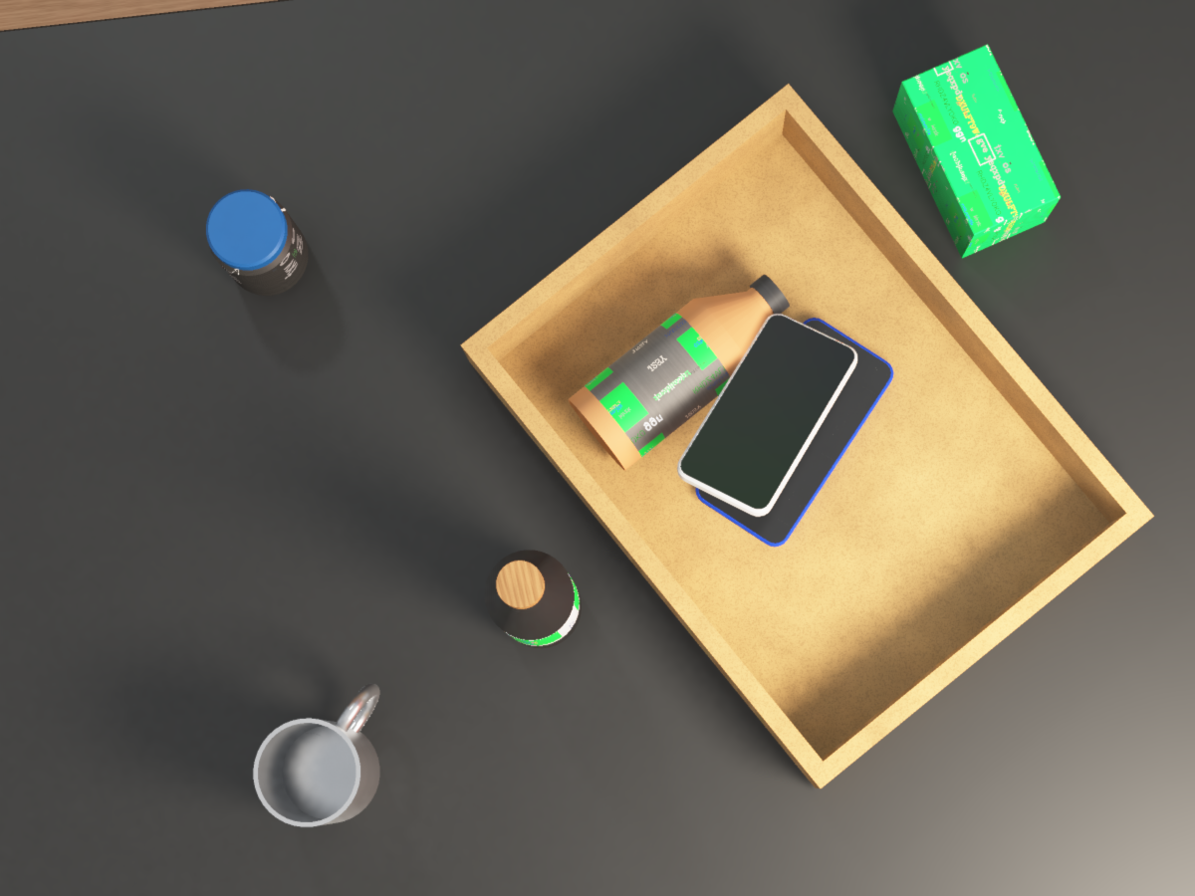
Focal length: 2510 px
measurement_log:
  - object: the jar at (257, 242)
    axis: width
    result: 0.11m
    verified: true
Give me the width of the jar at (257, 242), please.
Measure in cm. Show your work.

True size ≈ 11.0 cm (your figure)
So the width is 11.0 cm.
